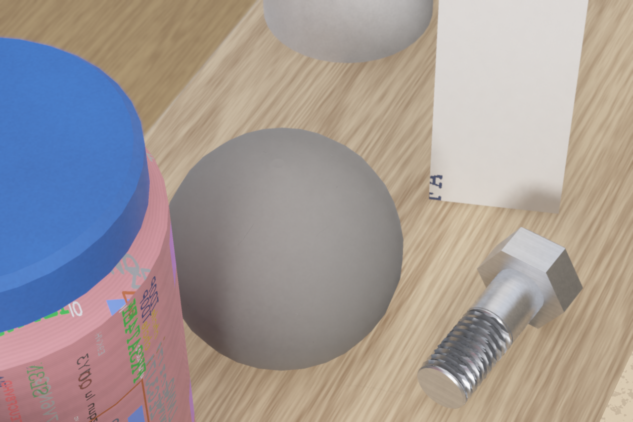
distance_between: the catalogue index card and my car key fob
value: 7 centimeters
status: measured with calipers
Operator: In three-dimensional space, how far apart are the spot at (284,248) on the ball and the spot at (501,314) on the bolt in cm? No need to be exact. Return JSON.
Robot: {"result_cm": 7}
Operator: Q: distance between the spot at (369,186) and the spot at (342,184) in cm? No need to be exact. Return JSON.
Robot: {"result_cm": 1}
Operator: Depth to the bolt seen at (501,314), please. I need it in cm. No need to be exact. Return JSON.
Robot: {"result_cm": 44}
